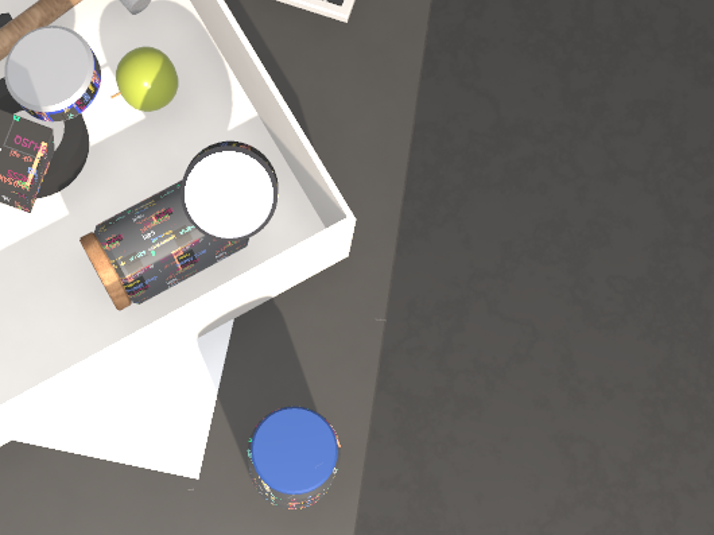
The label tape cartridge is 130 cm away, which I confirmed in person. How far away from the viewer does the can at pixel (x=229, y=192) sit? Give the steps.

True span ≈ 8.4 cm
Edge pixels: (181, 191), (278, 191)
Span in the image = 278 - 181 = 97 px
Focal length ≈ 1330 px
Depth = focal length * true span / span in the image = 1330 * 8.4 / 97 = 115.2 cm
